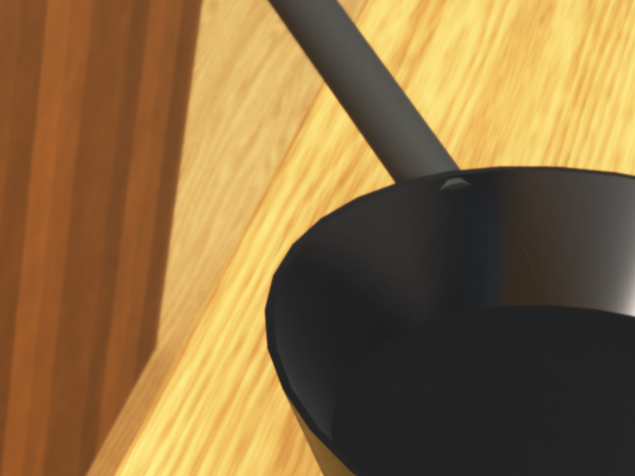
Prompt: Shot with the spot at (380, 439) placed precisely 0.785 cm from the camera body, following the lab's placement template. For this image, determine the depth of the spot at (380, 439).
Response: That 0.785 cm doesn't fit this picture. I'd estimate 0.785 metres.

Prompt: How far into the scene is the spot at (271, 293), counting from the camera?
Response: About 0.773 metres.

